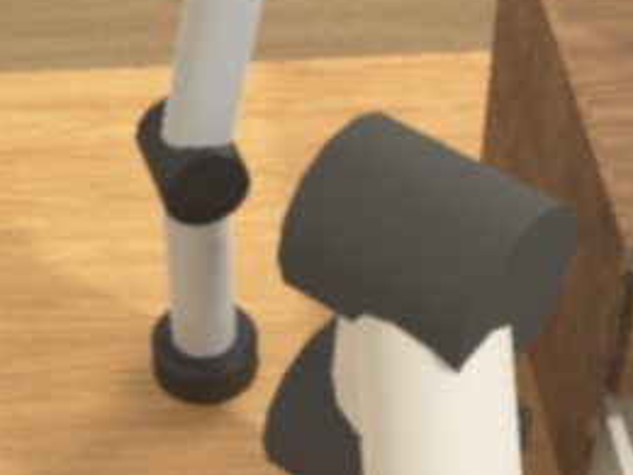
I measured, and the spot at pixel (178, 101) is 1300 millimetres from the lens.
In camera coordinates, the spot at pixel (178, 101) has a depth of 1300 millimetres.
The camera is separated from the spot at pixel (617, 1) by 1395 millimetres.
